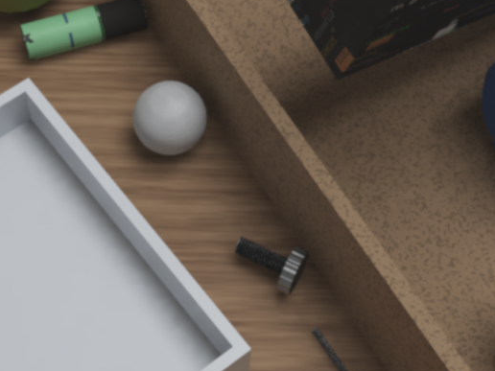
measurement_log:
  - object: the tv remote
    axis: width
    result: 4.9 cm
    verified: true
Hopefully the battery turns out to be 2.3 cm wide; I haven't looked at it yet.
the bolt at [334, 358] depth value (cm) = 65
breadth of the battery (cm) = 2
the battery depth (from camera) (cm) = 74
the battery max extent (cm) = 7.1
